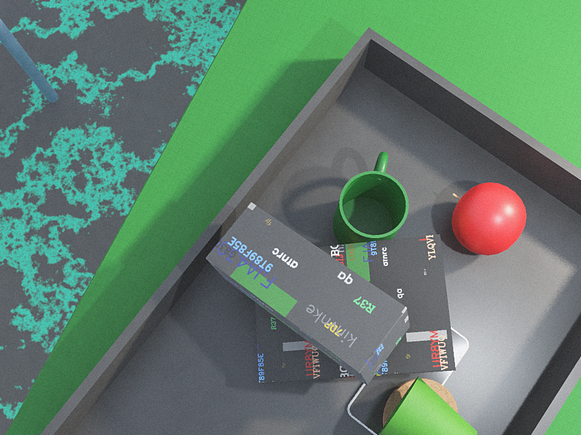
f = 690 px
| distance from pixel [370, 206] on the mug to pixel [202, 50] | 1.119 meters. |
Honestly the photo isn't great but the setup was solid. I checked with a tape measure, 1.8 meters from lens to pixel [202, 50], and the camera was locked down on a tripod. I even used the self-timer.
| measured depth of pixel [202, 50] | 1.8 meters. |
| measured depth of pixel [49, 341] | 1.614 meters. |
